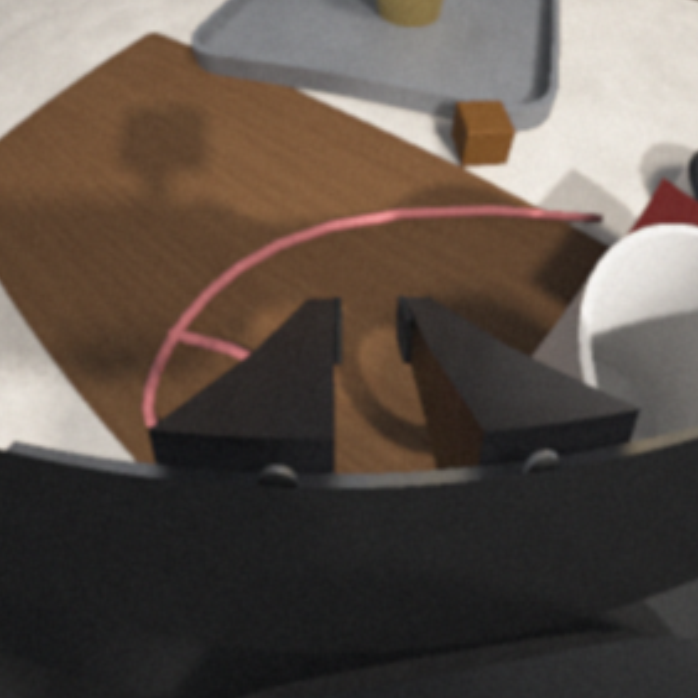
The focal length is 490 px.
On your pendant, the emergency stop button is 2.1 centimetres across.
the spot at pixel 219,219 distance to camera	25.7 centimetres
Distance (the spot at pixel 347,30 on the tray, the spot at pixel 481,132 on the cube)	17.1 centimetres
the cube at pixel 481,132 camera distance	24.2 centimetres
